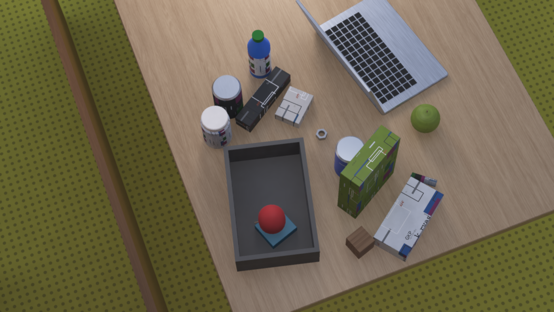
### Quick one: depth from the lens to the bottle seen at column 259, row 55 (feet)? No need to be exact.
About 8 ft.

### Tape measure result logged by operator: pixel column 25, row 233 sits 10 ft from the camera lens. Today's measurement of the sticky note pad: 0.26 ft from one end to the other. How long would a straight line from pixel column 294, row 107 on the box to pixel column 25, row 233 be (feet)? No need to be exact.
About 4 ft.

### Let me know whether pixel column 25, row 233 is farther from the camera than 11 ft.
Nope.

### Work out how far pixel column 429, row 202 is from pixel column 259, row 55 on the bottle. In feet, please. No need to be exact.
About 2 ft.

